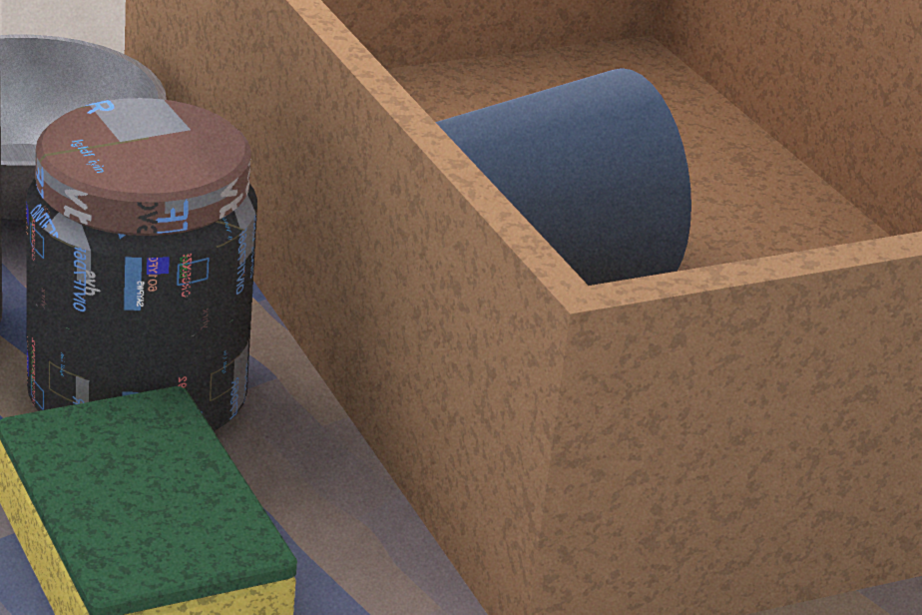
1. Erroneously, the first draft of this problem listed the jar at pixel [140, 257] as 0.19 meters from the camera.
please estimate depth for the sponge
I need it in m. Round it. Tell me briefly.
The camera is 0.66 meters from the sponge.
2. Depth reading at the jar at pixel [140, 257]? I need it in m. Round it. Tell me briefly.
It's about 0.7 meters away.
